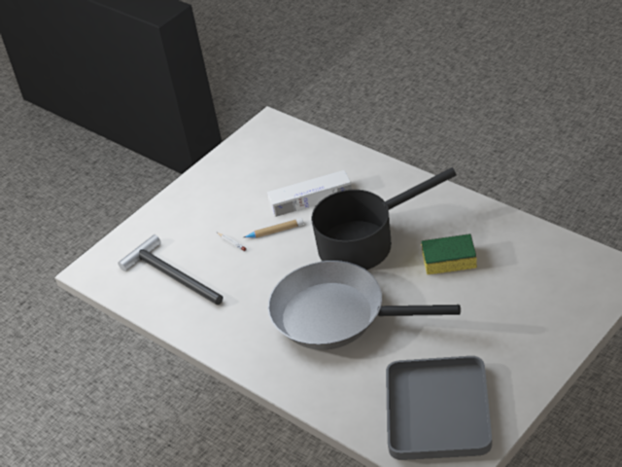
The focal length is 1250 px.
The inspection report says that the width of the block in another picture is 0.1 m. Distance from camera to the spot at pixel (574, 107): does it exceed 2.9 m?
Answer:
yes
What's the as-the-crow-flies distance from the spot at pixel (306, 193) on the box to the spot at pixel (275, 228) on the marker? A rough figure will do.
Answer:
Roughly 0.1 m.
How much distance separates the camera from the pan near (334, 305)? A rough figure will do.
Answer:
Estimated at 2.7 m.
